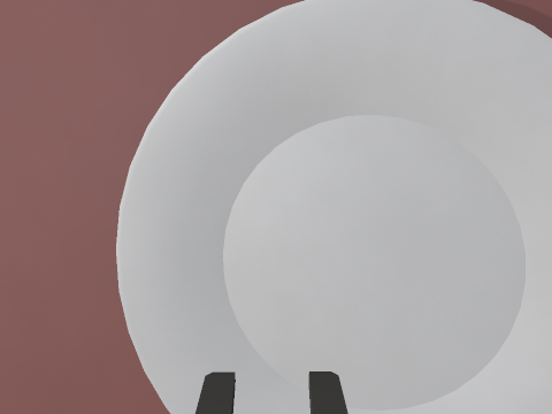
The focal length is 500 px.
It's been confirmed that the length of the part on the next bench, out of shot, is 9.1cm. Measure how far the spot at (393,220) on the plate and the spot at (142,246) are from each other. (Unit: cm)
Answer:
13.2cm
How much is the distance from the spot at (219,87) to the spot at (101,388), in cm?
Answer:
19.1cm
